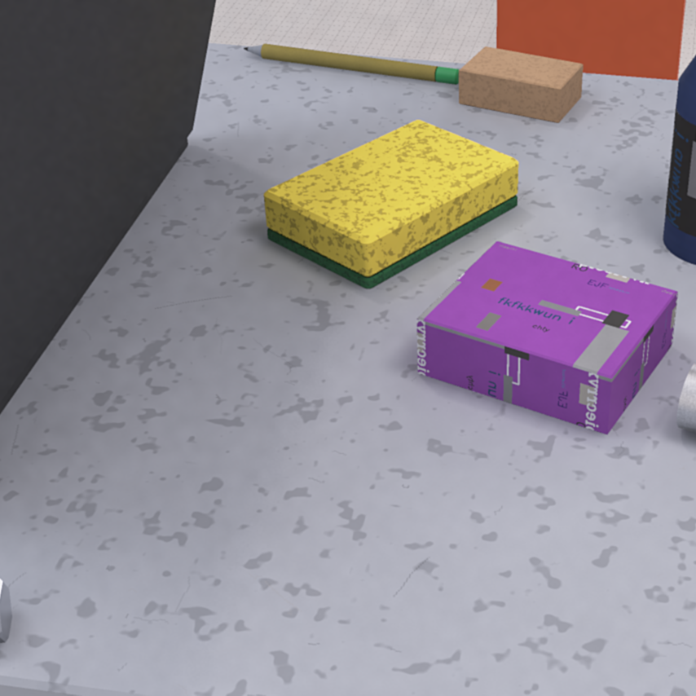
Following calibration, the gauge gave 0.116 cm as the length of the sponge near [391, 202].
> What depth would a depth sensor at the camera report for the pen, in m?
approximately 0.807 meters
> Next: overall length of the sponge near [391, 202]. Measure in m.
That 0.116 cm doesn't fit this picture. I'd estimate 0.116 meters.
